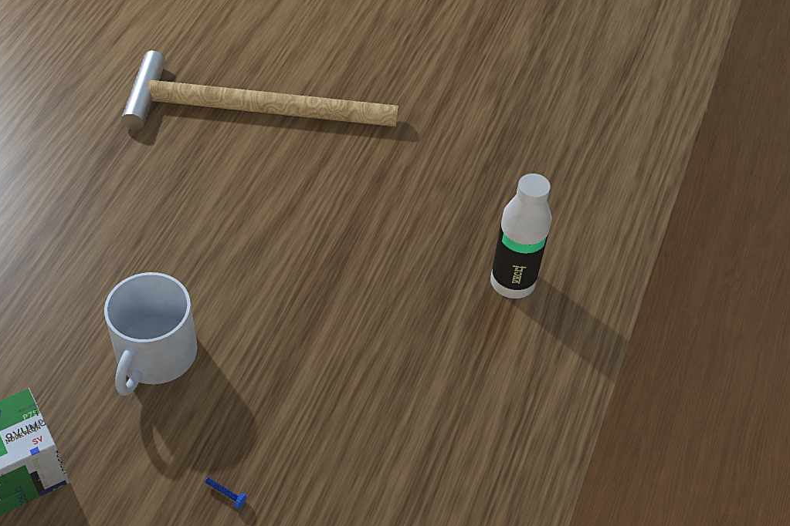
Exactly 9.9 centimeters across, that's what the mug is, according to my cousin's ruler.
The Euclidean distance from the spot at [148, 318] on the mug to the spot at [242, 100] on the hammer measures 39.2 centimeters.
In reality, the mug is 9.9 centimeters wide.
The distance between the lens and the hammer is 165.4 centimeters.
